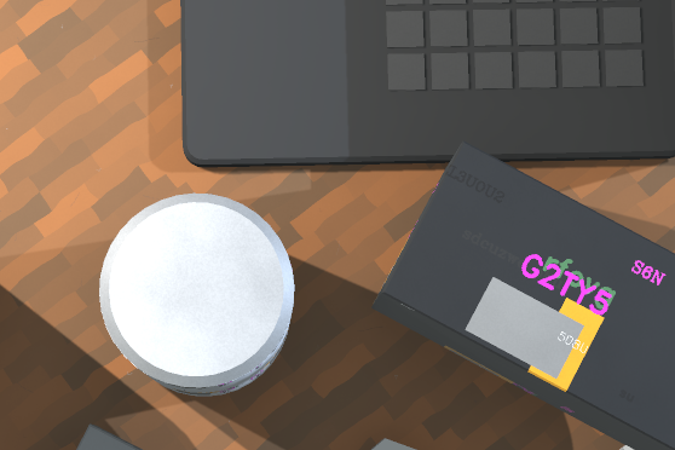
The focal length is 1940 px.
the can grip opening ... 7.5 cm
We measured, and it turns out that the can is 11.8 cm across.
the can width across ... 11.8 cm
